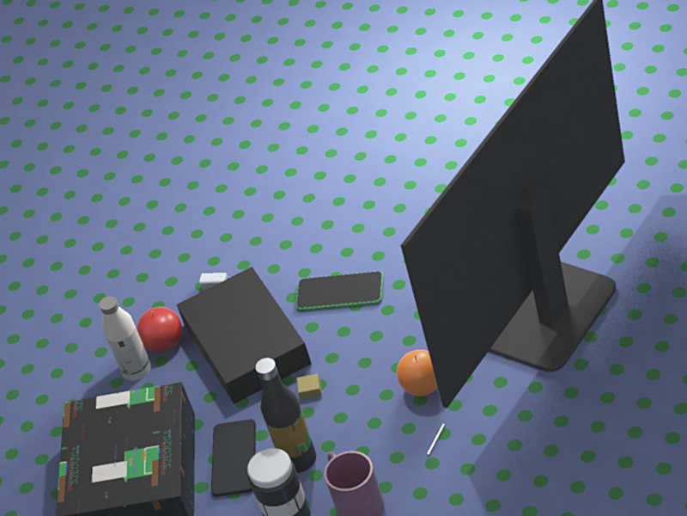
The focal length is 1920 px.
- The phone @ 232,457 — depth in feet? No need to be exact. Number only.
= 10
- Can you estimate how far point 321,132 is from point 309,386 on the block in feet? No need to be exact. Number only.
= 2
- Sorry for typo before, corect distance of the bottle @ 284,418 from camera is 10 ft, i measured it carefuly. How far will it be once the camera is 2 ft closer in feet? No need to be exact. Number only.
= 8
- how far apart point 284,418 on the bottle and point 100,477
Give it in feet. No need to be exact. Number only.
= 1
